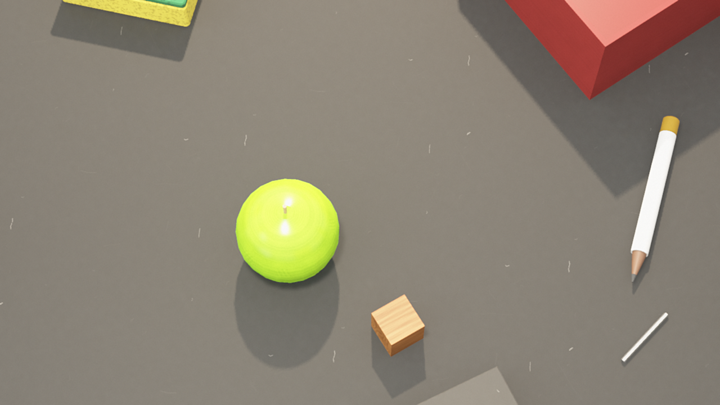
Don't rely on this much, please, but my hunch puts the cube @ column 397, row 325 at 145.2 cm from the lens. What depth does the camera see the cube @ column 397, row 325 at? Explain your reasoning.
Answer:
Actual size ≈ 3.0 cm
Edge pixels: (378, 336), (416, 314)
Size in pixels = √((416 − 378)² + (336 − 314)²) = 44 px
Focal length ≈ 1510 px
Distance from the camera = focal length × actual size ÷ size in pixels = 1510 × 3.0 ÷ 44 = 103.0 cm
